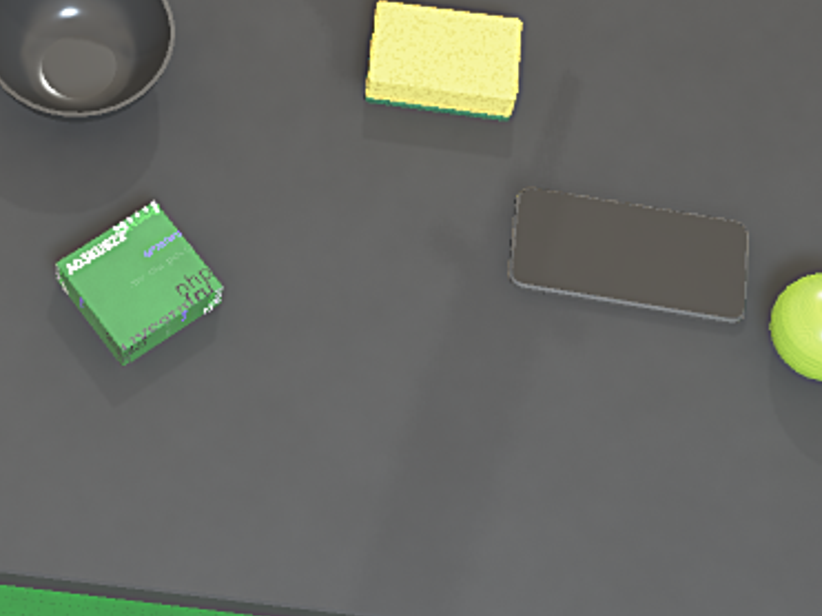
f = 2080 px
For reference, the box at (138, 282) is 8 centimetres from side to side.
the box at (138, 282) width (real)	8 centimetres.
